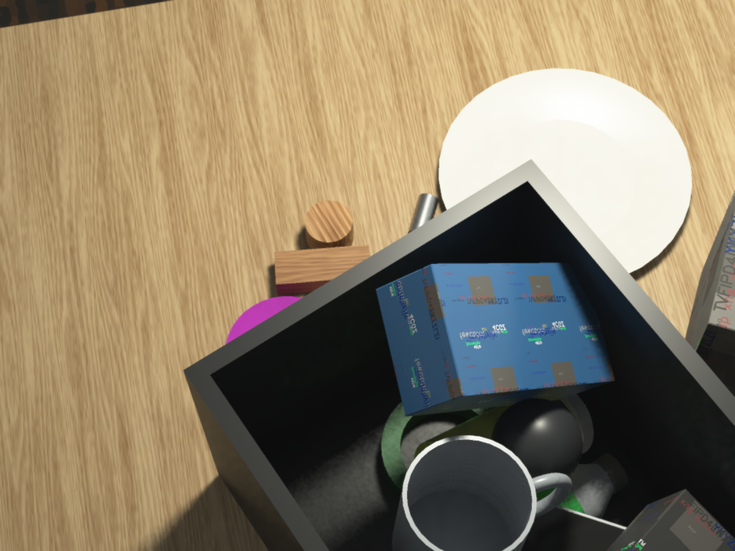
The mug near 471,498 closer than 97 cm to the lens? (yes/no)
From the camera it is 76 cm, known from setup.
Yes
